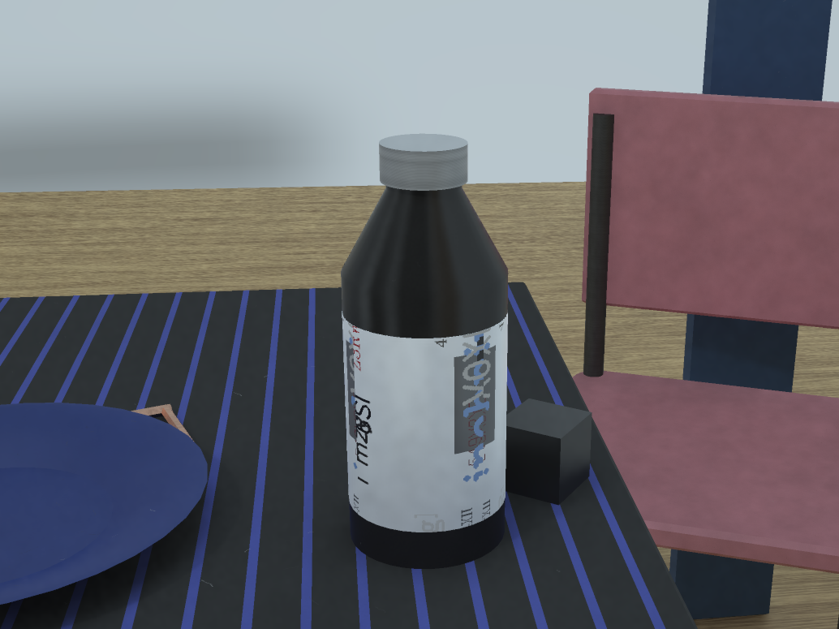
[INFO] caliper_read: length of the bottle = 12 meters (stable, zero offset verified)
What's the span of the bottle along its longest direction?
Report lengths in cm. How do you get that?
12 meters can't be right, so I'll go by the picture.
Distance from the camera ≈ 42.9 cm
Edges: (424, 134), (424, 568)
Apparent span = 568 - 134 = 434 px
Focal length ≈ 1230 px
Real span = distance from the camera * apparent span / focal length = 42.9 * 434 / 1230 = 15.1 cm
